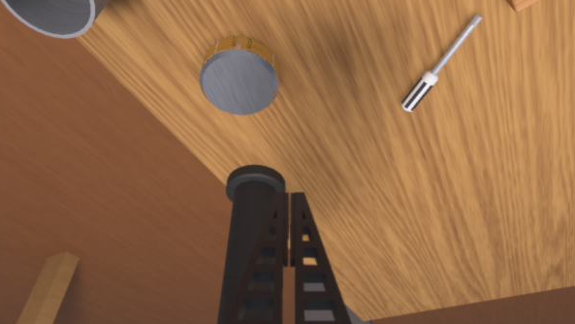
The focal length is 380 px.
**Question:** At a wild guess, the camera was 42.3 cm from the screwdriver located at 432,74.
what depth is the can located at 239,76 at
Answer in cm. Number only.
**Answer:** 39.4

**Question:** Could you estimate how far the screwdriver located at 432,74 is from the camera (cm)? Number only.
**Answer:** 41.9

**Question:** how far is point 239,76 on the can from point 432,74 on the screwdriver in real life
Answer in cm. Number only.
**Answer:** 21.1

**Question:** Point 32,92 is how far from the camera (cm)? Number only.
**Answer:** 132.6

